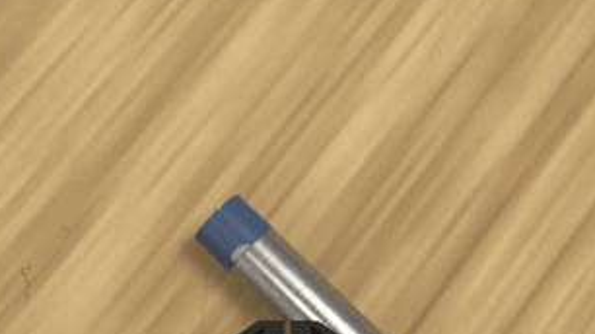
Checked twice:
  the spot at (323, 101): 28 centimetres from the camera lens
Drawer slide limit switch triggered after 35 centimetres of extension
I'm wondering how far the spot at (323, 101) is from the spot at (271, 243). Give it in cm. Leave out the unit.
5.6
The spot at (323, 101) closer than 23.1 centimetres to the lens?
no
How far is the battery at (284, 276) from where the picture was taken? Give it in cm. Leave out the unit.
24.8
